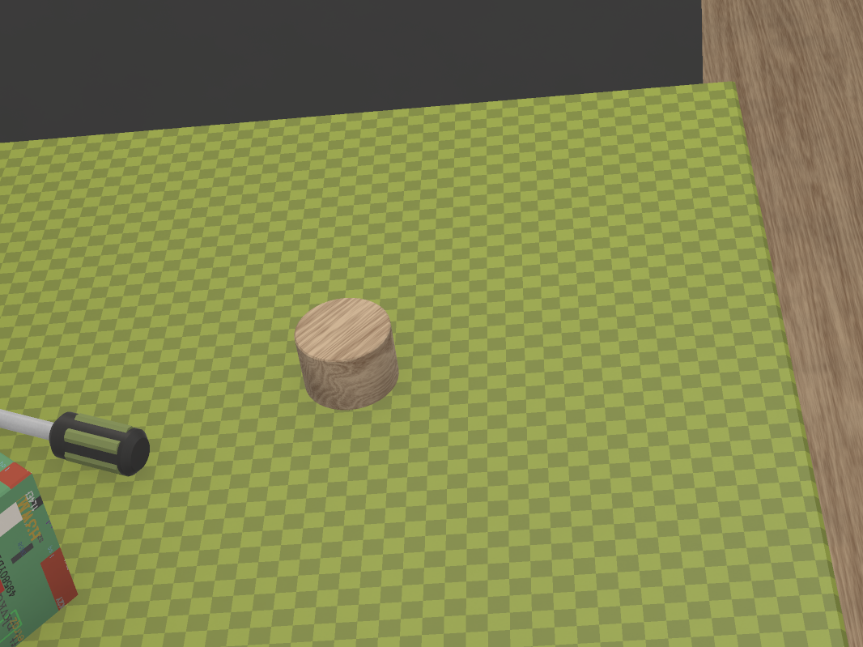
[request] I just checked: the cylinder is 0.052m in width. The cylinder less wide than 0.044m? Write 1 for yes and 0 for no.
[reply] 0
